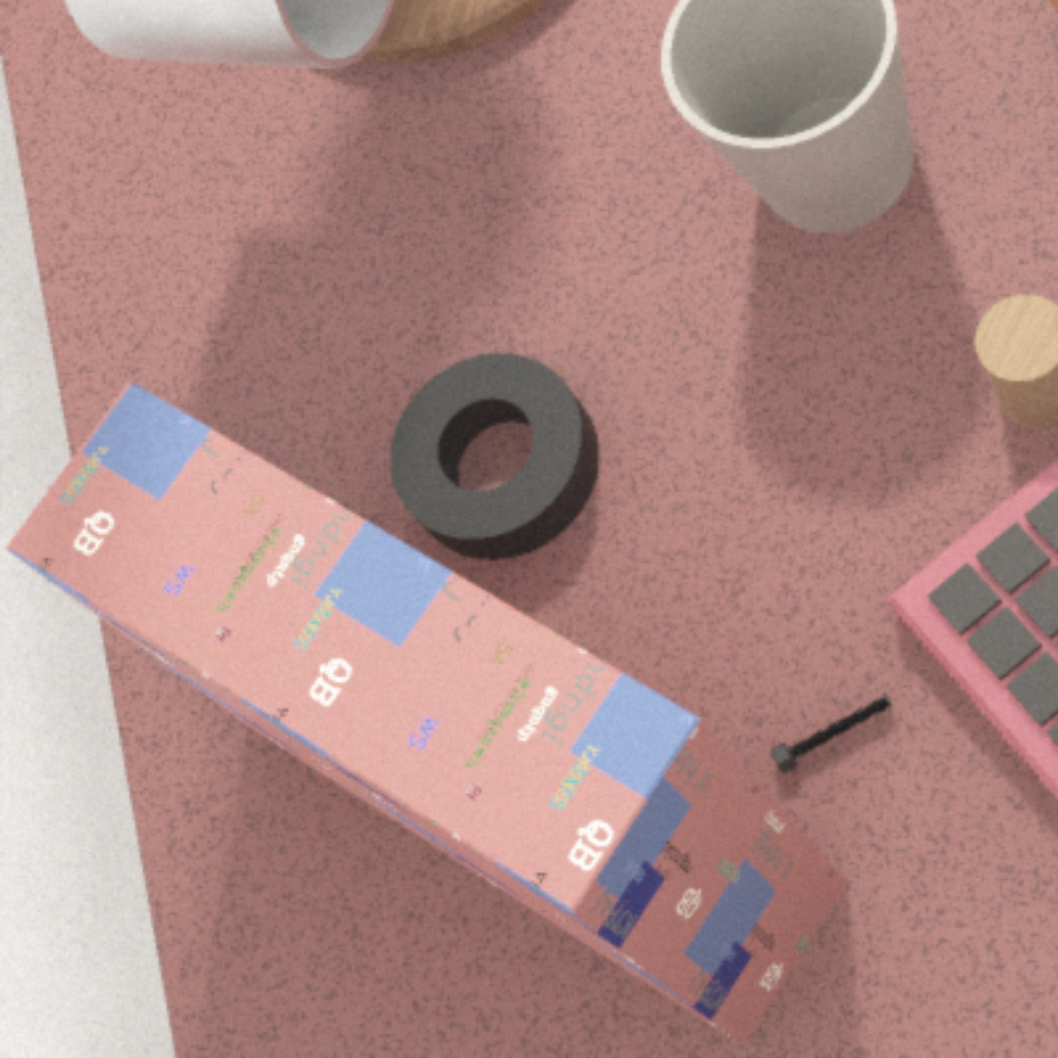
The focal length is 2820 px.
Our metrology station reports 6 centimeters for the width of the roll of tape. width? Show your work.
Real span = 6.0 cm (as stated)
So the width is 6.0 cm.
